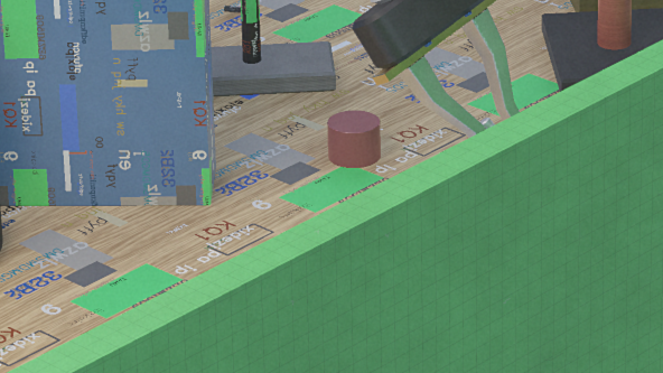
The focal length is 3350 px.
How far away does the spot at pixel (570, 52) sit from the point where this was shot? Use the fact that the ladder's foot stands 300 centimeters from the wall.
234 centimeters
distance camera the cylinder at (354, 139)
221 centimeters
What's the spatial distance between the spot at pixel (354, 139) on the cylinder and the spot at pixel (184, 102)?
13 centimeters
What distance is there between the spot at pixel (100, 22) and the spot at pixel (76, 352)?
77 centimeters
